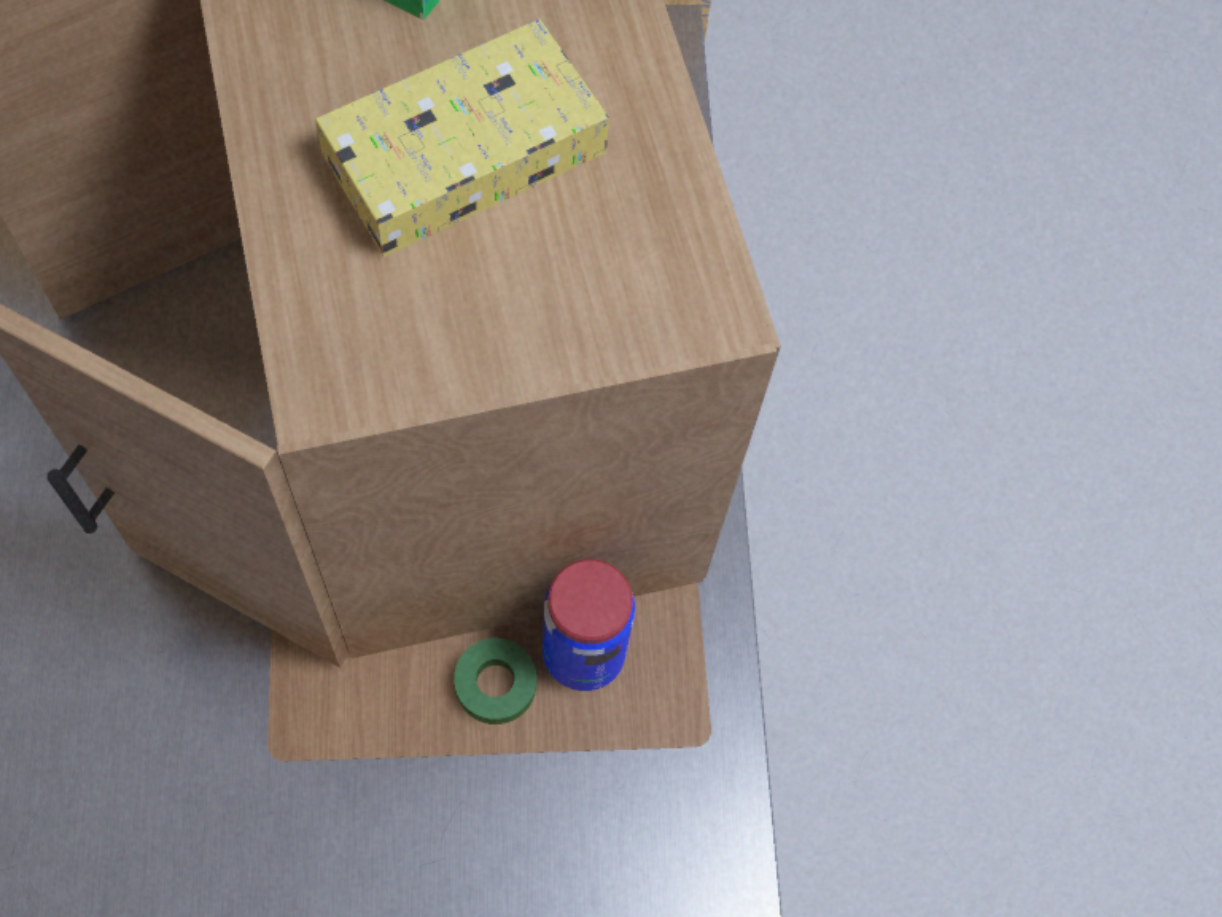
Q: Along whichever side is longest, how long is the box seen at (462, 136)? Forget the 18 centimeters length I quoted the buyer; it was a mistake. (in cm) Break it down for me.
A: Distance from the camera ~ 97.4 cm
Endpoints: (344, 190), (582, 78)
Size in the image = sqrt((582 - 344)**2 + (190 - 78)**2) = 263 px
Focal length ~ 1550 px
Real size = distance from the camera * size in the image / focal length = 97.4 * 263 / 1550 = 16.5 cm
